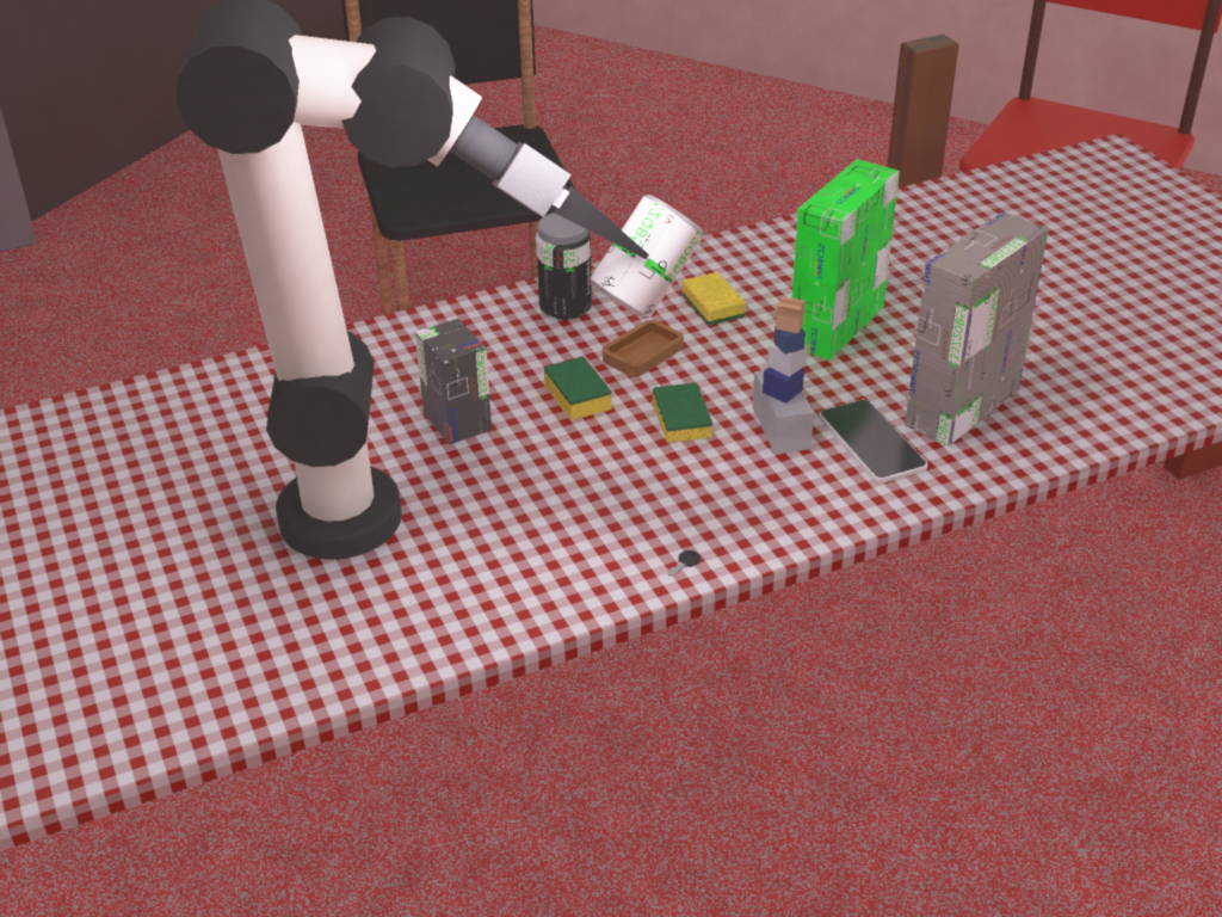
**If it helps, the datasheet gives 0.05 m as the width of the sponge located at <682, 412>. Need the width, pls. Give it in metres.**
0.05 m

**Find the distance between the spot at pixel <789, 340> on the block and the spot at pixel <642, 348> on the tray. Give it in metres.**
Roughly 0.24 m

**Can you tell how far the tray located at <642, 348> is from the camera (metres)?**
Roughly 1.69 m

